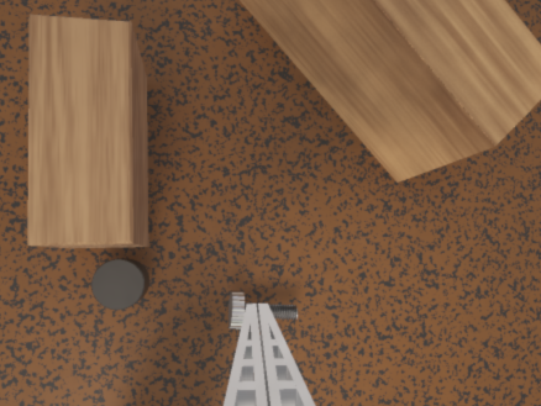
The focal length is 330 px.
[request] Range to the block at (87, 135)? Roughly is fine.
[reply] 16 cm
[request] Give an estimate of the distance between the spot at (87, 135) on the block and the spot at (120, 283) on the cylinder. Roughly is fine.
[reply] 8 cm
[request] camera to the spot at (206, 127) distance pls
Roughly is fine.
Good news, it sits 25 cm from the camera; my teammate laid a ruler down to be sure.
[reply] 25 cm
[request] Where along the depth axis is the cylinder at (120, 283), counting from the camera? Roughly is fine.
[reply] 20 cm
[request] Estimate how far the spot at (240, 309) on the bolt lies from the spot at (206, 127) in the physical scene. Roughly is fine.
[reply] 13 cm
